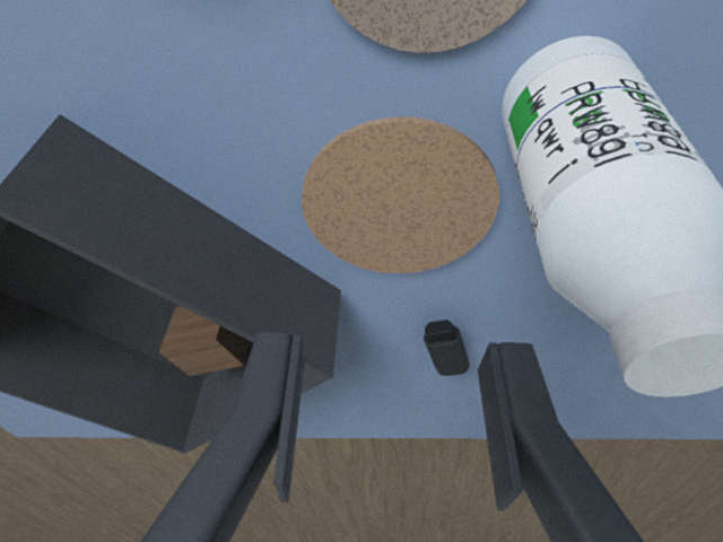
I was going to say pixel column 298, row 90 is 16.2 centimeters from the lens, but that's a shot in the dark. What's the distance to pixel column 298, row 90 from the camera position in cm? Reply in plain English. The camera is separated from pixel column 298, row 90 by 21.2 centimeters.
